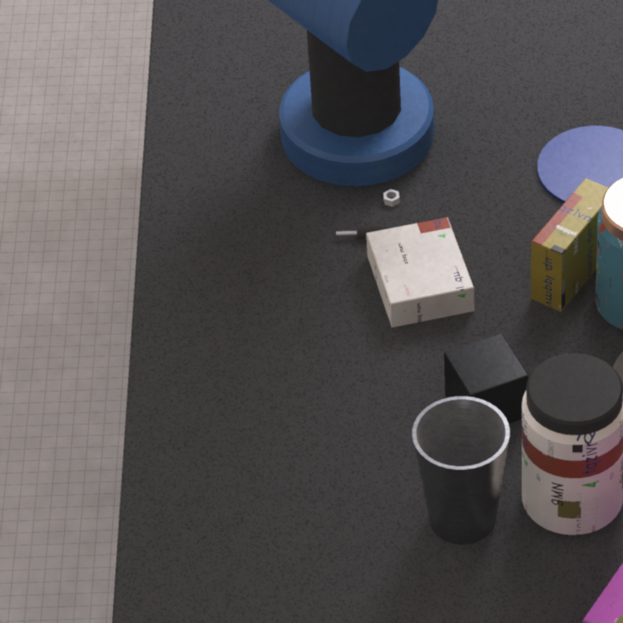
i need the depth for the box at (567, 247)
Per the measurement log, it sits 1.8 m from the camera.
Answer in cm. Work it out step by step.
Depth = 180.0 cm (given)
So the depth is 180.0 cm.
